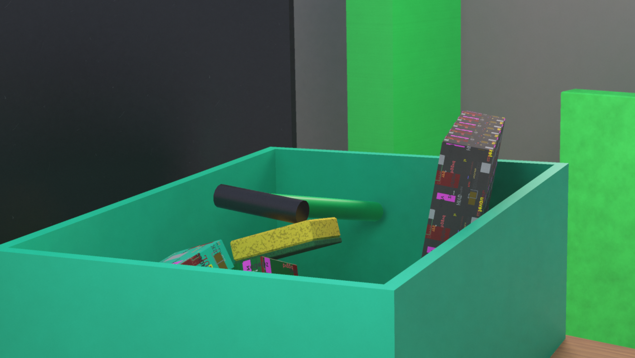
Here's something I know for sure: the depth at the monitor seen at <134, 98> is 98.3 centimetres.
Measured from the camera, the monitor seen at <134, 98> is 98.3 centimetres away.
